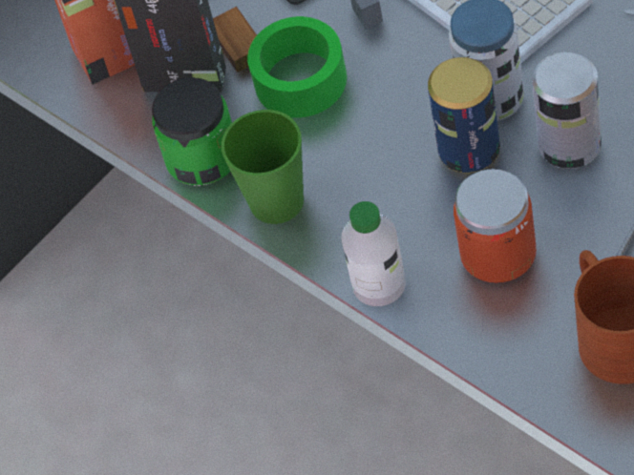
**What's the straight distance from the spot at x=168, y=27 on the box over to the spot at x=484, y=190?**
1.3 feet

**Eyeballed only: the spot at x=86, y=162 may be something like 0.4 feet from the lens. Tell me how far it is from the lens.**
11.1 feet

